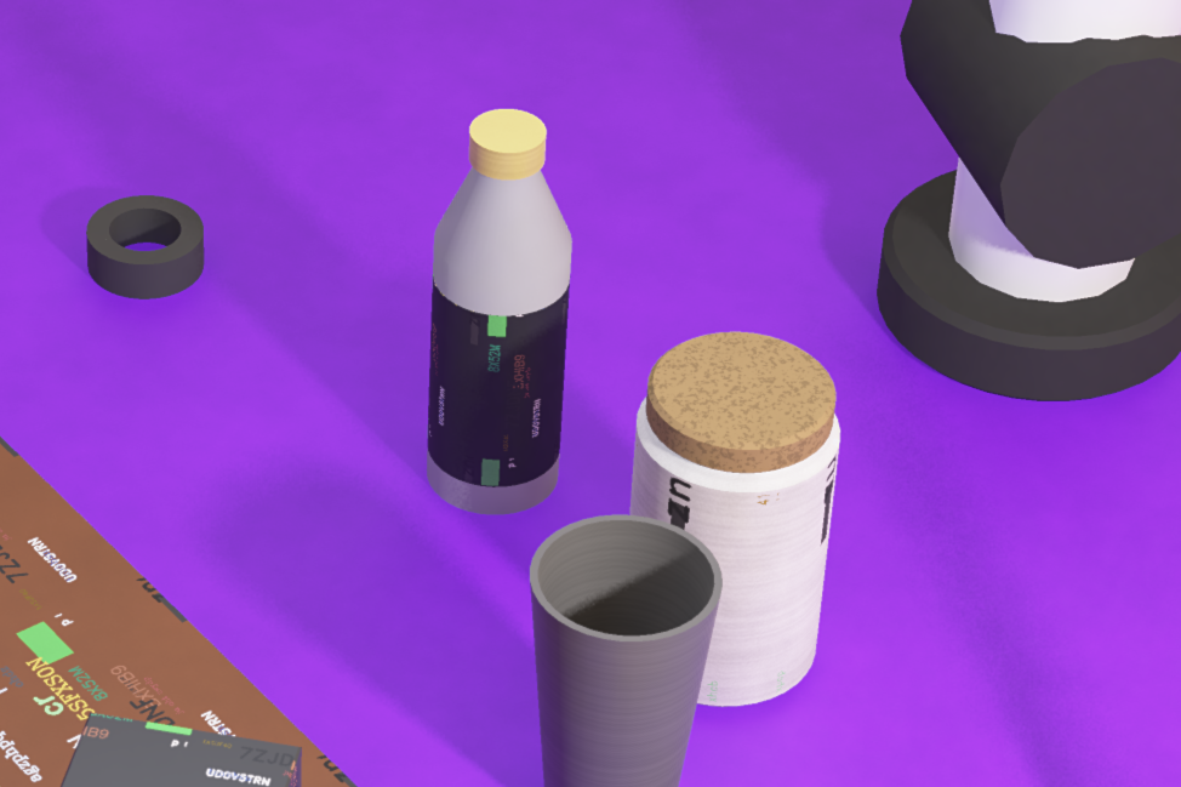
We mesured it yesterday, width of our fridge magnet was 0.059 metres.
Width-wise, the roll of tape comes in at 0.05 metres.
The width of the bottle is 0.05 metres.
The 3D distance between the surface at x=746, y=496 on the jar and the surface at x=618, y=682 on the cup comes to 0.1 metres.
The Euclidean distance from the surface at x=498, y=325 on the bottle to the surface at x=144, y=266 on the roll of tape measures 0.22 metres.
